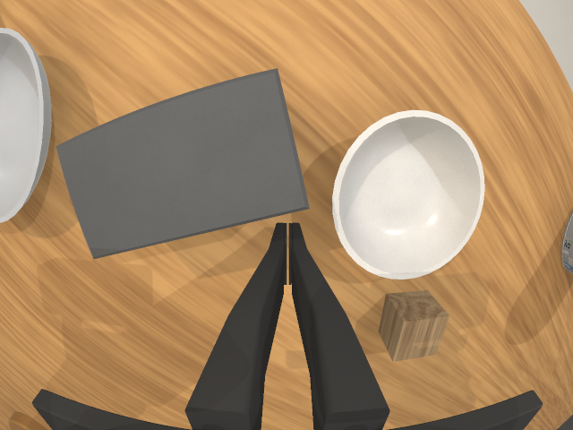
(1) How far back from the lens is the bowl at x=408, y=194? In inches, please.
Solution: 6
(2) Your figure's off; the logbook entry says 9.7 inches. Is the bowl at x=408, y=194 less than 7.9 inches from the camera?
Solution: no
